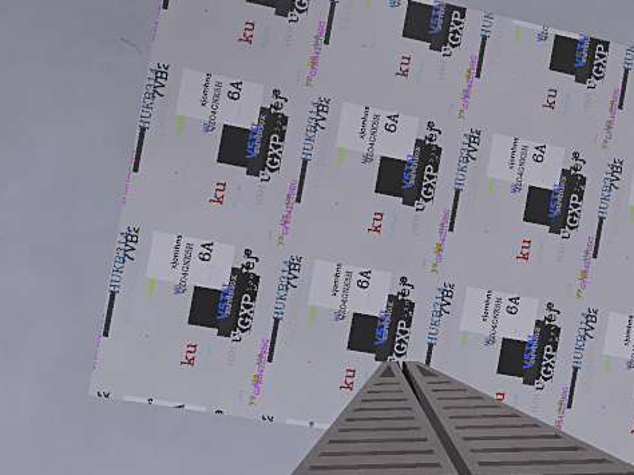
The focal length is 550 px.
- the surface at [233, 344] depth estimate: 25.2 centimeters
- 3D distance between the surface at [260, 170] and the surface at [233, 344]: 8.2 centimeters
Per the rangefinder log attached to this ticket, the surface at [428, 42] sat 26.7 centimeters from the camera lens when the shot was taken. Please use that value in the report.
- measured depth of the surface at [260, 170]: 25.4 centimeters
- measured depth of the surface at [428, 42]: 26.7 centimeters
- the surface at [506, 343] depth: 27.3 centimeters
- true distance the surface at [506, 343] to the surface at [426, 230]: 6.8 centimeters
